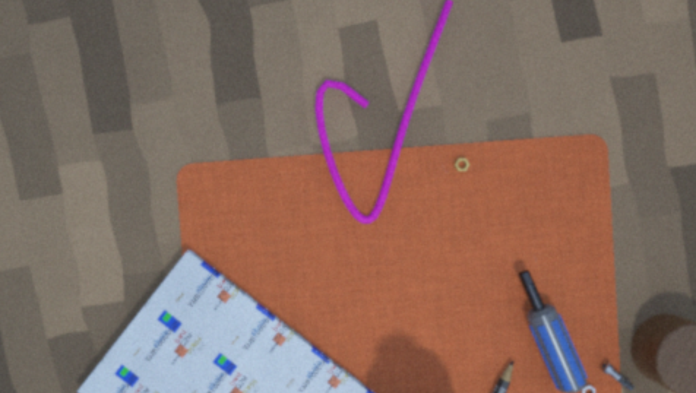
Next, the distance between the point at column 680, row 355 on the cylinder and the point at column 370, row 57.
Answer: 319 millimetres
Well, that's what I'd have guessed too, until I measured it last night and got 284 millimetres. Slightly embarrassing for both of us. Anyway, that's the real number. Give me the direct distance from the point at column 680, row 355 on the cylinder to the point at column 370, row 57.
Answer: 284 millimetres
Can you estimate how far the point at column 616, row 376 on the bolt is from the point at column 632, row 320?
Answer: 41 millimetres
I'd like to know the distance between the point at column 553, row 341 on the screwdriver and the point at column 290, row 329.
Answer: 178 millimetres
